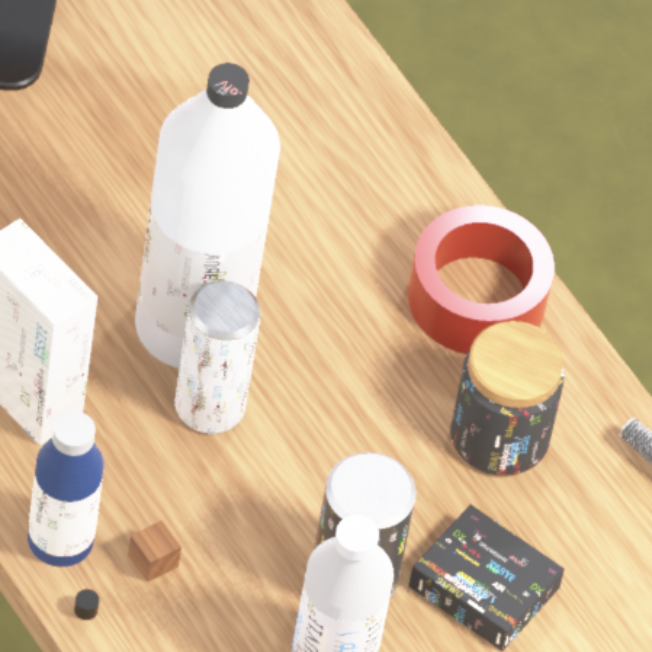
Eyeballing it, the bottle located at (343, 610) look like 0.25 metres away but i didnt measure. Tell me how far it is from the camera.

4.53 metres.

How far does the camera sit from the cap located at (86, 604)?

4.63 metres.

